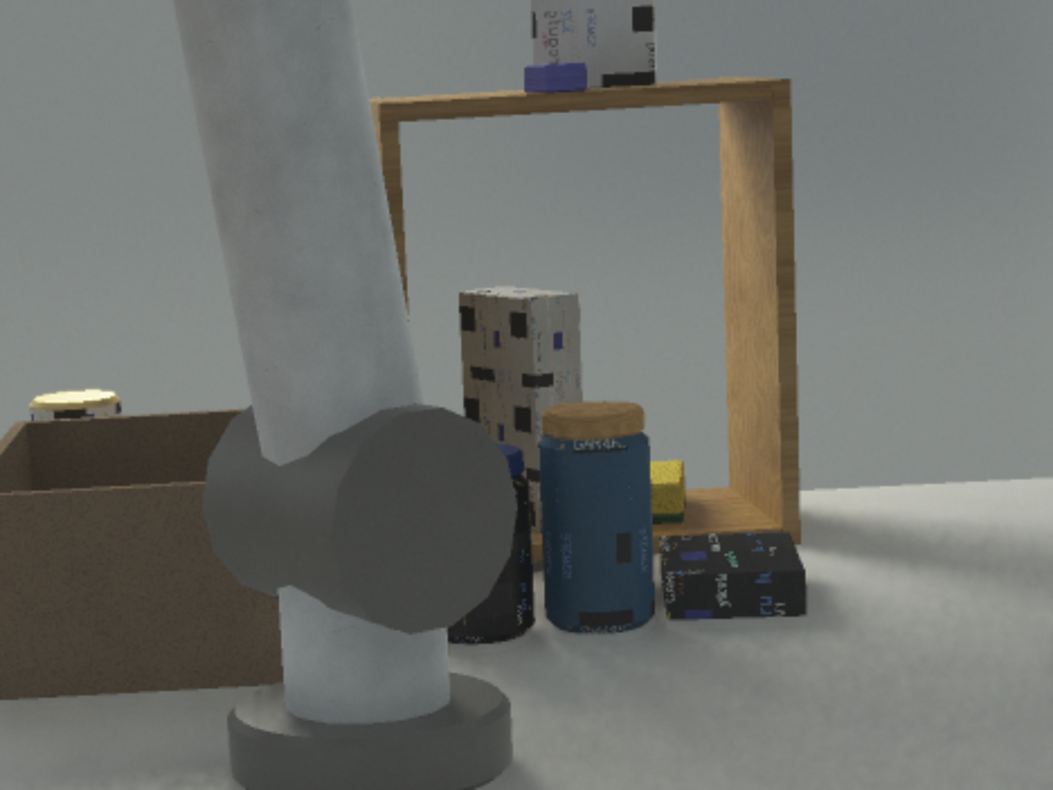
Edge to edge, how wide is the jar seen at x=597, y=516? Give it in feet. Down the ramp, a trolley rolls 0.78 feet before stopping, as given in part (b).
0.2
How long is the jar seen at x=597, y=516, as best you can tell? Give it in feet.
0.5
